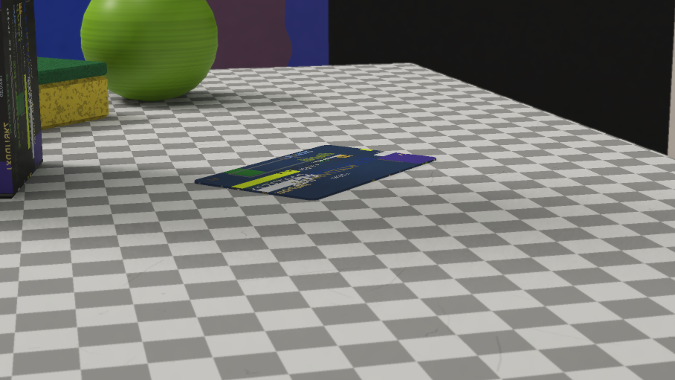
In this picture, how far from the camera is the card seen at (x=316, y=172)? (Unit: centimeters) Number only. 43.6
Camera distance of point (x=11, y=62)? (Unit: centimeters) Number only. 40
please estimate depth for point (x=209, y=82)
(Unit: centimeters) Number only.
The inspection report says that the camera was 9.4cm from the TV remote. 70.1
